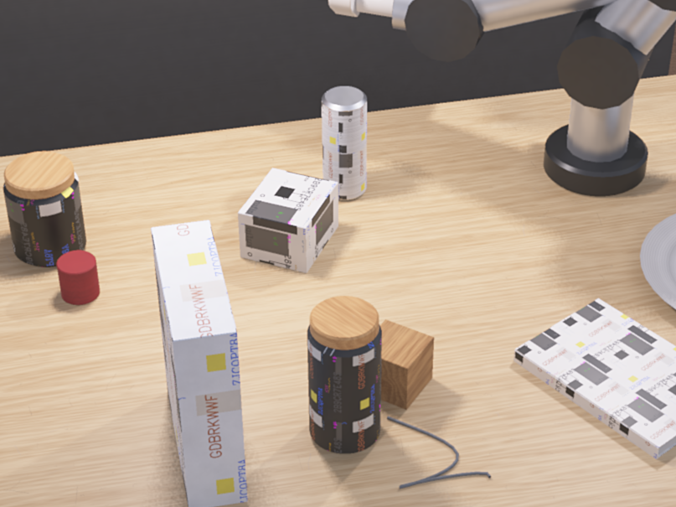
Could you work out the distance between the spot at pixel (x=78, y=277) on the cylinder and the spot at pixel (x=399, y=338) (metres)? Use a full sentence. The distance from the spot at pixel (x=78, y=277) on the cylinder to the spot at pixel (x=399, y=338) is 0.37 m.
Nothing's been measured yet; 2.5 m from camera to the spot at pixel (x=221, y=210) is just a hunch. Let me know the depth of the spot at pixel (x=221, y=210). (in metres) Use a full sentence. The spot at pixel (x=221, y=210) is at a depth of 1.75 m.
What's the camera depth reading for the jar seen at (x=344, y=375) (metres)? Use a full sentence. The camera sees the jar seen at (x=344, y=375) at a depth of 1.36 m.
